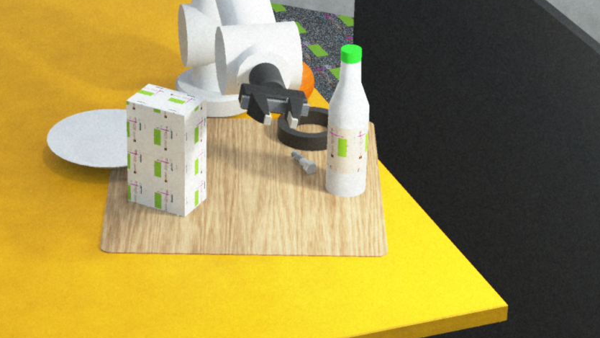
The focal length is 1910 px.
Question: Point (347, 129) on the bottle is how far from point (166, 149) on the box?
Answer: ~0.9 feet

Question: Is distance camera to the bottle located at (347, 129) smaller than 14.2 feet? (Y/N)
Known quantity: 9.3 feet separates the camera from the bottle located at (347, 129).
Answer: Y

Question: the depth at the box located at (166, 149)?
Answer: It's 9.1 feet away.

